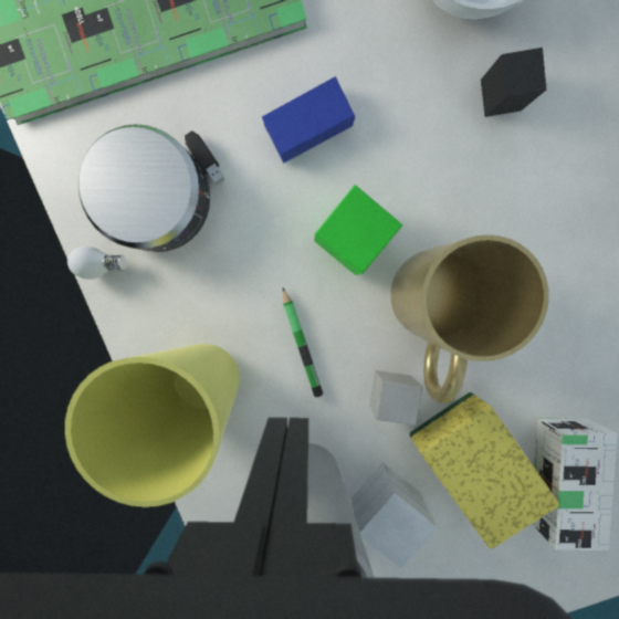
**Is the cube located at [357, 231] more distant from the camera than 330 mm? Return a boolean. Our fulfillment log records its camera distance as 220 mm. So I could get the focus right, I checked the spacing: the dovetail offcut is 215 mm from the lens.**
False.

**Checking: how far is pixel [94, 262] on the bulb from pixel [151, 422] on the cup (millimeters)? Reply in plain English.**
Straight line: 125 mm.

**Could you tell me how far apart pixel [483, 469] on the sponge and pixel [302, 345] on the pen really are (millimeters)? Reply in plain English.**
Straight line: 162 mm.

